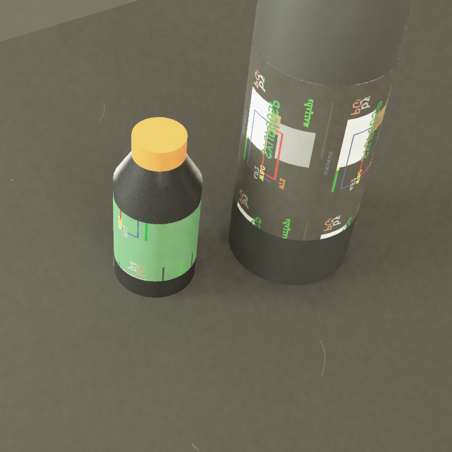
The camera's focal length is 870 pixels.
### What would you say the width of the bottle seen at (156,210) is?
It's about 4.9 centimeters across.

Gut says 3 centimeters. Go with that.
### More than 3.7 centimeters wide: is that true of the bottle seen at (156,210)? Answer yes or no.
Yes.

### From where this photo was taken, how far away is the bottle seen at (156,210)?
I'd estimate 47.2 centimeters.

